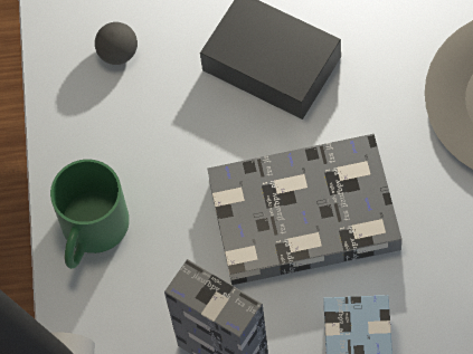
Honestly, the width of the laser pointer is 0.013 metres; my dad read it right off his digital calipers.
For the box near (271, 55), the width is 0.14 metres.
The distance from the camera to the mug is 2.08 metres.
